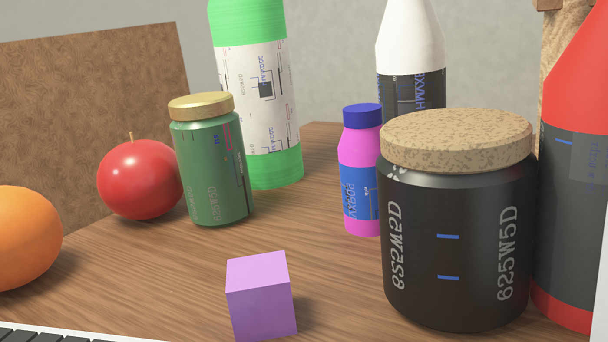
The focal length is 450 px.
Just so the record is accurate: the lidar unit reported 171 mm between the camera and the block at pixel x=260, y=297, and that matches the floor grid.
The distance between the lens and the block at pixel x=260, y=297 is 171 mm.
